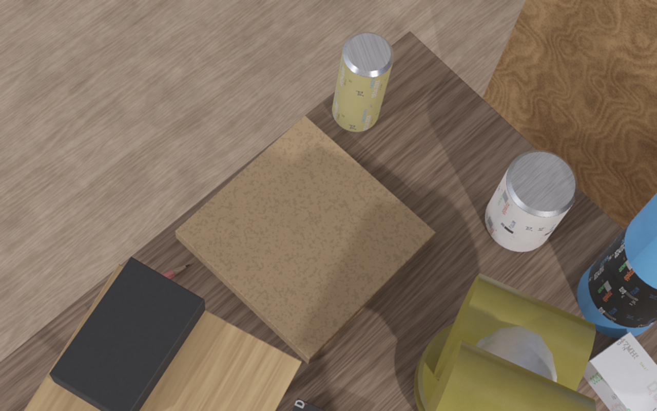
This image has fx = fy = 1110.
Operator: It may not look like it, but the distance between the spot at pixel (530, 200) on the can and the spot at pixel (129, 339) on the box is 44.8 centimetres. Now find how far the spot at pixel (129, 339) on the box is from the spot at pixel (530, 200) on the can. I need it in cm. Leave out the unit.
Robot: 44.8
